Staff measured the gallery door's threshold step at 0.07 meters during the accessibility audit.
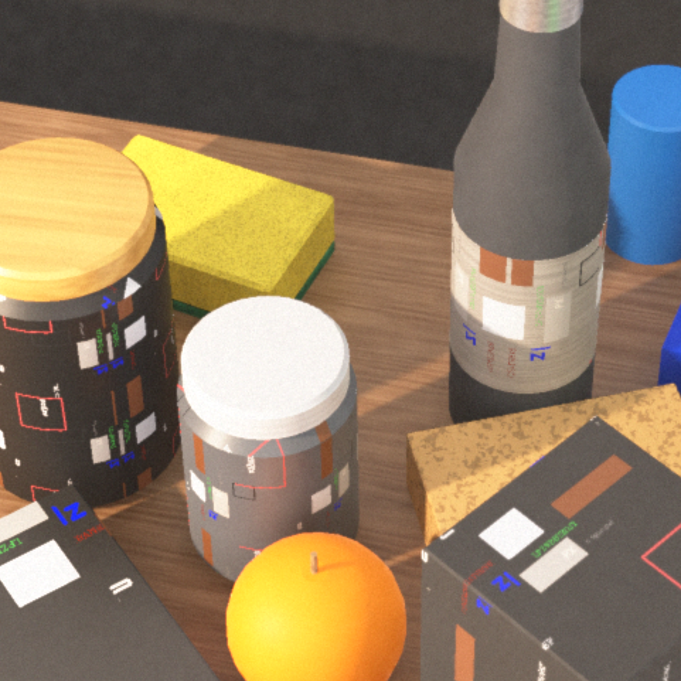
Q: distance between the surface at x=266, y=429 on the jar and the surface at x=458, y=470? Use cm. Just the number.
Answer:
10.2
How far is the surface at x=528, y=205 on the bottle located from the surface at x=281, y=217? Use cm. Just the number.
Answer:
18.2
